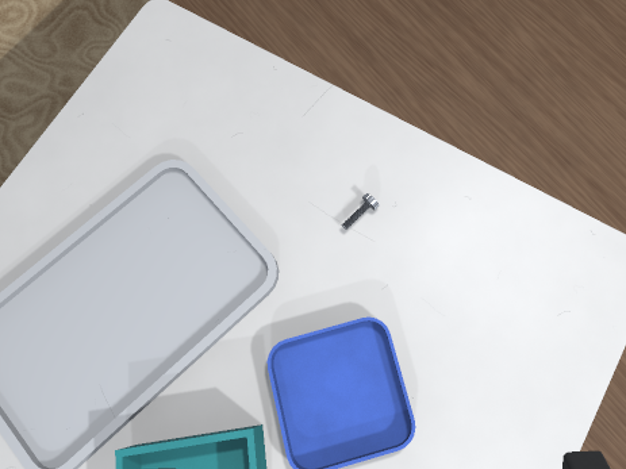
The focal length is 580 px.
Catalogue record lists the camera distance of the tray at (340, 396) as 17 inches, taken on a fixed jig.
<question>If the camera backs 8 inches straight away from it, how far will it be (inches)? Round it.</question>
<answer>25 inches</answer>
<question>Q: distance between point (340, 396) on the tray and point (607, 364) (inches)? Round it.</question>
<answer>around 8 inches</answer>
